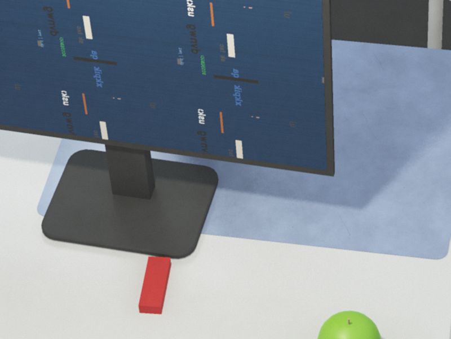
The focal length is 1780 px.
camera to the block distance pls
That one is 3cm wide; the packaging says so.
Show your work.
Actual size = 3.0 cm (your figure)
Opposite edges: (143, 283), (166, 287)
Apparent size = sqrt((166 - 143)**2 + (287 - 283)**2) = 23 px
Depth = focal length * actual size / apparent size = 1780 * 3.0 / 23 = 232.2 cm
